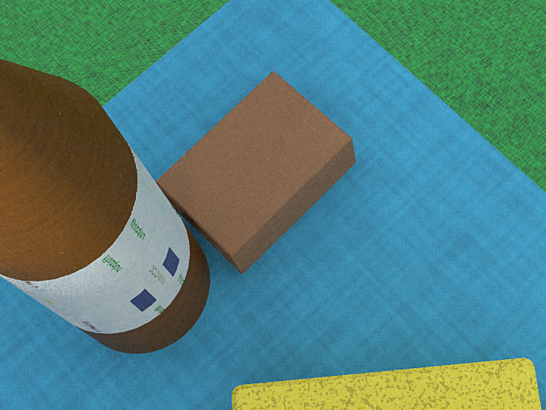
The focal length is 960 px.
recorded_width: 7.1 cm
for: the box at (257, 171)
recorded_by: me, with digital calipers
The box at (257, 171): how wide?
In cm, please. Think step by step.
Physical size: about 7.1 cm, as given
So the width is 7.1 cm.
